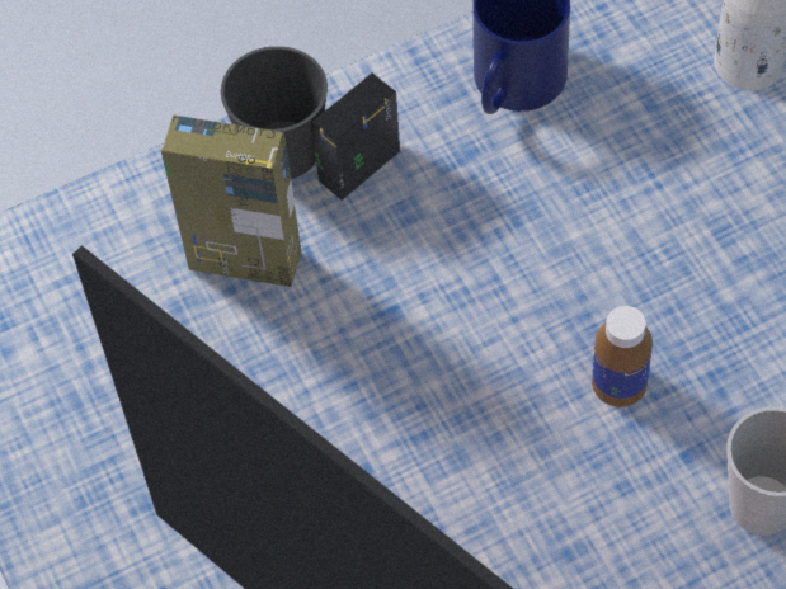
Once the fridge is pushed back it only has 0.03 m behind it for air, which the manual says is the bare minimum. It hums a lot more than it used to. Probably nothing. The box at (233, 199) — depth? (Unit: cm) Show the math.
Physical size: about 9.7 cm
Endpoints: (174, 209), (292, 191)
Apparent size = sqrt((292 - 174)^2 + (209 - 191)^2) = 119 px
Focal length: about 2100 px
Depth = focal length * physical size / apparent size = 2100 * 9.7 / 119 = 171.2 cm
